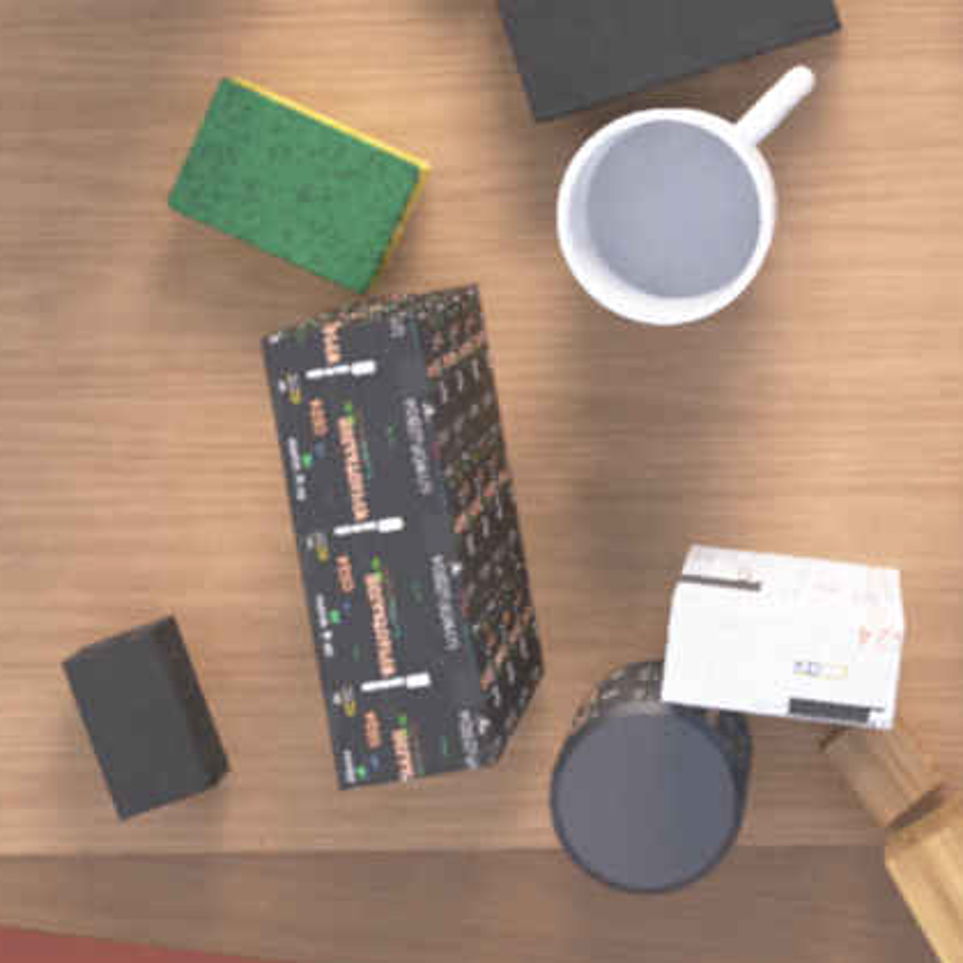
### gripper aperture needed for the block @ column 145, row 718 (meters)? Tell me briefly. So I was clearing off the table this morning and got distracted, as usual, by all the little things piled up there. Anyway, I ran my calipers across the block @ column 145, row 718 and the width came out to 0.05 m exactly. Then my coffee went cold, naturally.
0.05 m wide.

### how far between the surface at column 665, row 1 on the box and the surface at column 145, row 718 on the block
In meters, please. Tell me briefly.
I get 0.38 m.

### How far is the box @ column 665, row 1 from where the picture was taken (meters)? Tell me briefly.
1.55 m from the camera.

